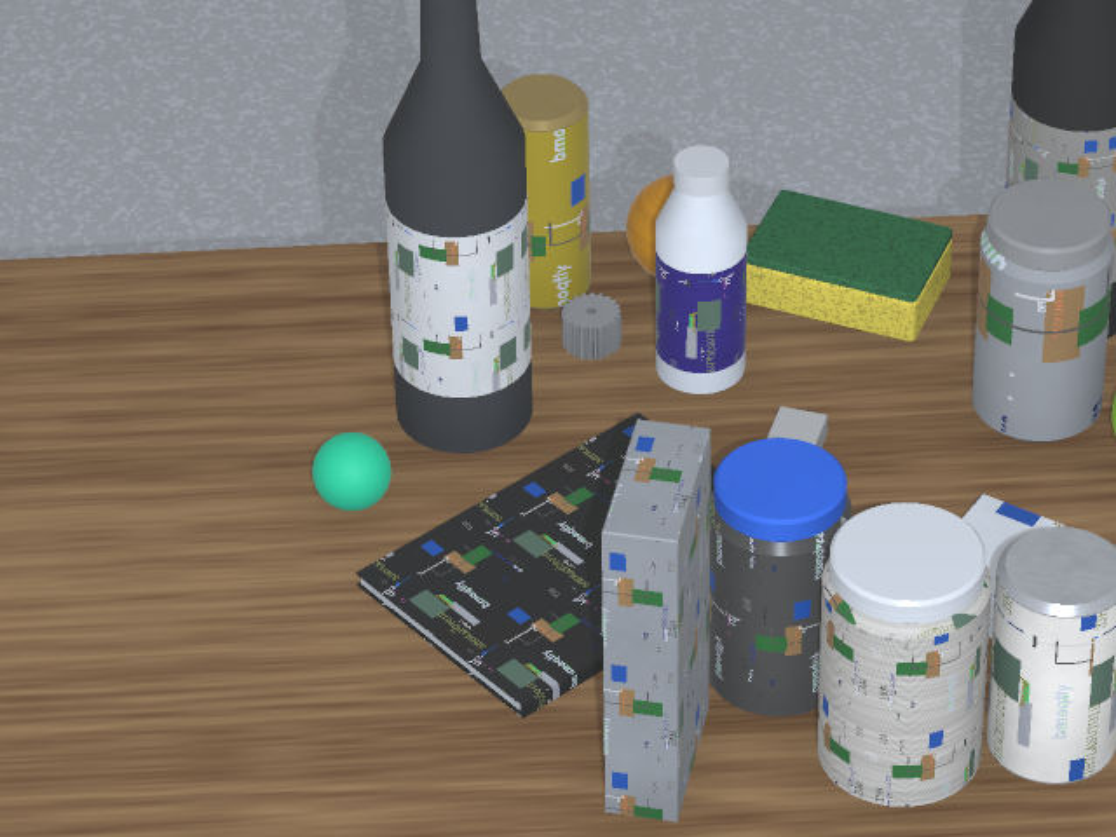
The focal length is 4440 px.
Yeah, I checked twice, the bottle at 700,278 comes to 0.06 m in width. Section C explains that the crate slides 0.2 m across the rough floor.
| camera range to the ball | 2.92 m. |
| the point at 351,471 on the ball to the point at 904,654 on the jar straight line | 0.45 m. |
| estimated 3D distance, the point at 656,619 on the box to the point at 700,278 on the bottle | 0.42 m. |
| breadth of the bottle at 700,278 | 0.06 m. |
